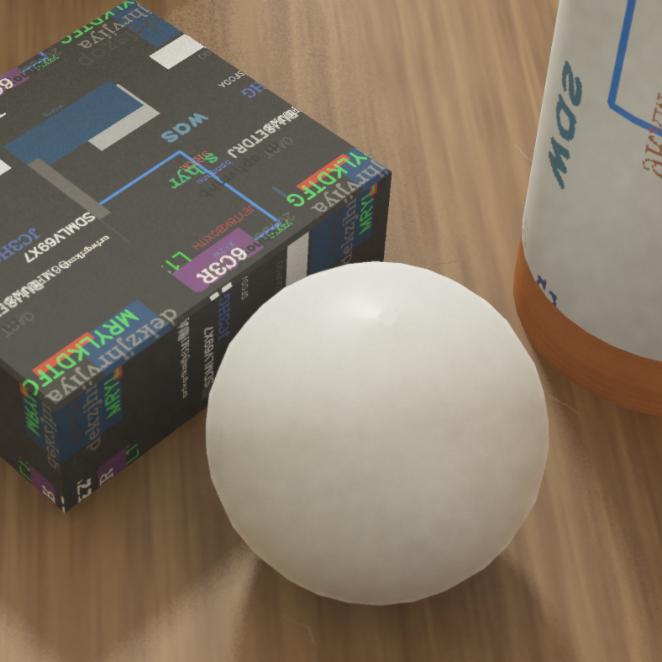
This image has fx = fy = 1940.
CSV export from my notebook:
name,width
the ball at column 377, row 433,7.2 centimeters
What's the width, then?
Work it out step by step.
Real span = 7.2 cm (given)
So the width is 7.2 cm.
